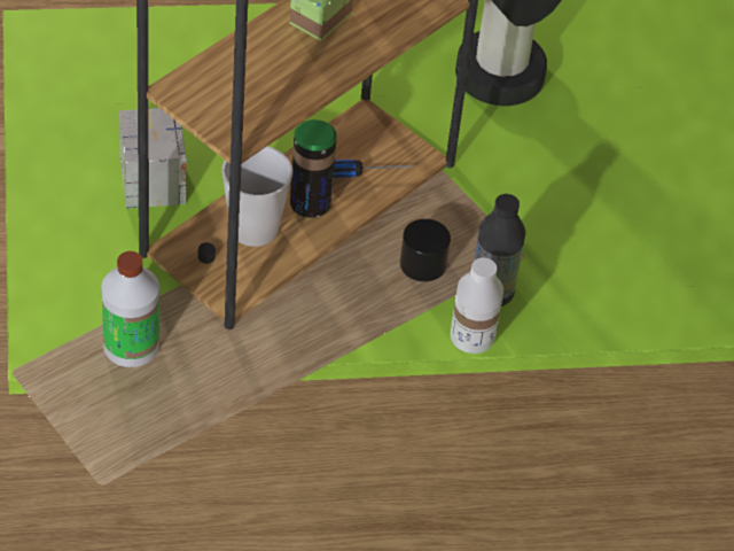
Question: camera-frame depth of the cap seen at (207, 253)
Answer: Roughly 2.86 m from the viewpoint.

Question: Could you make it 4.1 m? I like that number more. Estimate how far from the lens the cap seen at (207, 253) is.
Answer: 2.86 m or so.

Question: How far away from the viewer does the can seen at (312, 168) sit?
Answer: The camera is 2.85 m from the can seen at (312, 168).

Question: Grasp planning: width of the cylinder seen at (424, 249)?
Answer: 0.06 m

